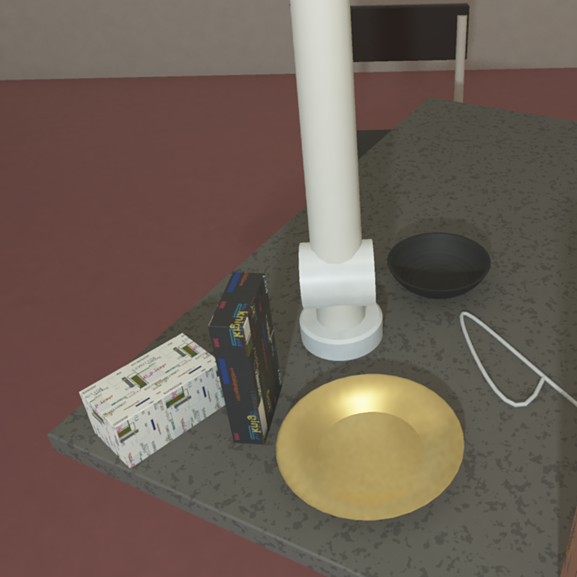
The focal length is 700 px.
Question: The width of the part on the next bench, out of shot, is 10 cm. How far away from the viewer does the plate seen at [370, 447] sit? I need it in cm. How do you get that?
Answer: Physical span ≈ 19.9 cm
Edges: (275, 447), (463, 447)
Span in the image = 463 - 275 = 188 px
Depth = focal length * physical span / span in the image = 700 * 19.9 / 188 = 74.1 cm
